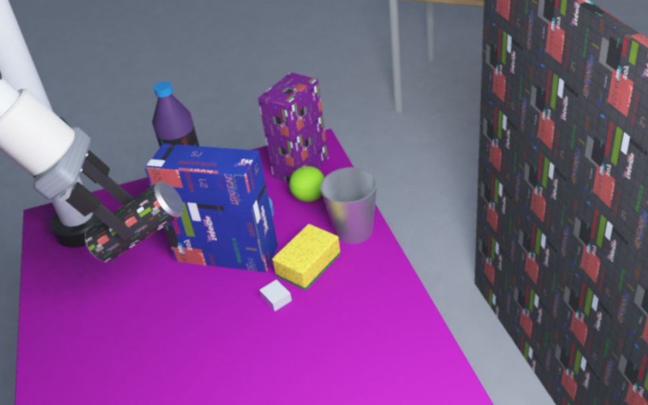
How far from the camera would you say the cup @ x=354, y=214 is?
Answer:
Its depth is about 111.7 centimetres.
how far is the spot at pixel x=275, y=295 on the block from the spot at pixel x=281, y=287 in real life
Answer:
Estimated: 1.7 centimetres.
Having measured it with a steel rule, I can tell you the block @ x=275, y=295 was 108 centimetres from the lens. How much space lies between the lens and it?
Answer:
That's 108 centimetres.
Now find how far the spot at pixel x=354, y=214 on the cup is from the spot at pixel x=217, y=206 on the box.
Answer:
I get 21.2 centimetres.
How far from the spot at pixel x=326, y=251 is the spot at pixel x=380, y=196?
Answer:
Straight line: 109.4 centimetres.
